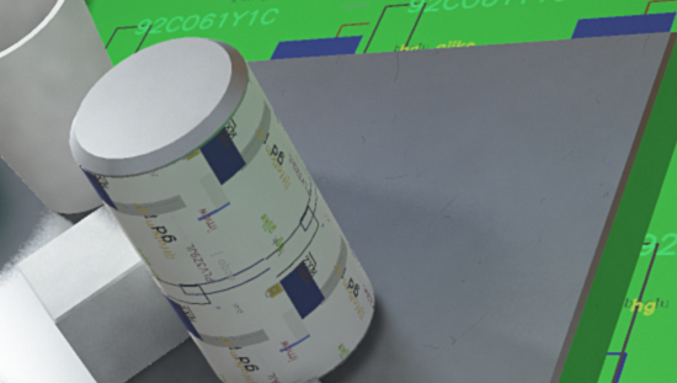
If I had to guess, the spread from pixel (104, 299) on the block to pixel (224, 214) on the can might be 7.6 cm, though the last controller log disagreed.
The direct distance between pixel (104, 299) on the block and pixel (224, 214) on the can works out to 9.6 cm.
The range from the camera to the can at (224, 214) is 71.8 cm.
